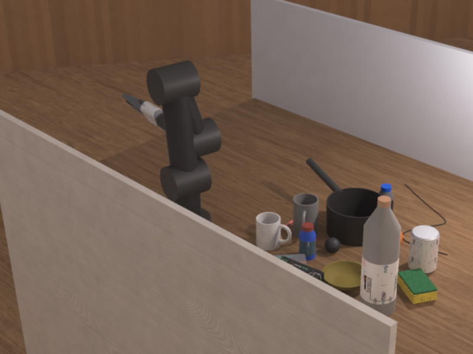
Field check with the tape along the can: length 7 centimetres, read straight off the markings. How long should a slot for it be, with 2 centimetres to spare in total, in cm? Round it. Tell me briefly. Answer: That comes to 9 centimetres.
